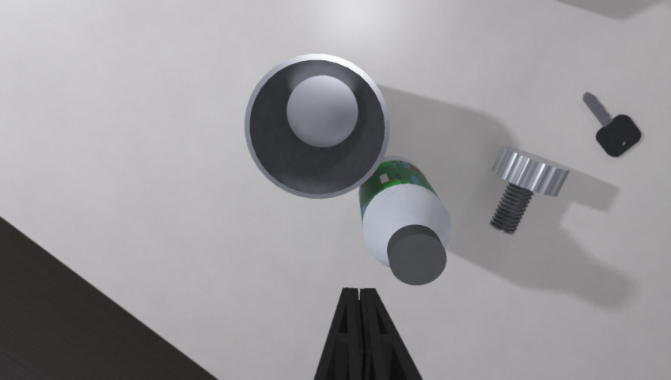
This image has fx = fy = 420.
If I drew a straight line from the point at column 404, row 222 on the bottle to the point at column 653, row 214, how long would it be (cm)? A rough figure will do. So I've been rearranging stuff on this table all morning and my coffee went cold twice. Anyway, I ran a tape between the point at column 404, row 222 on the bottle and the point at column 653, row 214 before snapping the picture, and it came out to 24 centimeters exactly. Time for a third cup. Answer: The point at column 404, row 222 on the bottle and the point at column 653, row 214 are 24 centimeters apart.
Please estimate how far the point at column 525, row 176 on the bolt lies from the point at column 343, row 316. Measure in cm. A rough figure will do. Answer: As the crow flies, the point at column 525, row 176 on the bolt to the point at column 343, row 316 is 20 centimeters.
